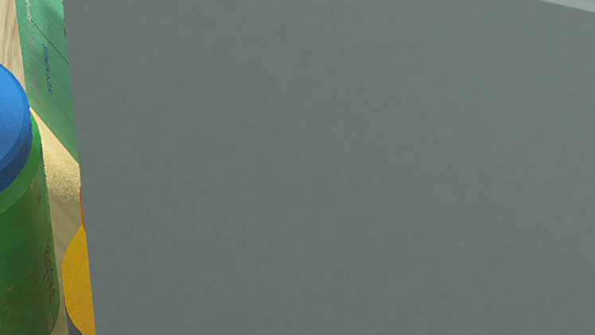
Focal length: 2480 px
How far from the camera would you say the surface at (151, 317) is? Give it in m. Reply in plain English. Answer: Somewhere near 0.524 m.
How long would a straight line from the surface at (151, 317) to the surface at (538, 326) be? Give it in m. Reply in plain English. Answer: It comes to 0.087 m.
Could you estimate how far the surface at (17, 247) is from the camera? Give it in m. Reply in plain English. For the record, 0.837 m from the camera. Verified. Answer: Depth: 0.837 m.
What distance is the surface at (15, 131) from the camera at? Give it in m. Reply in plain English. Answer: 0.809 m.
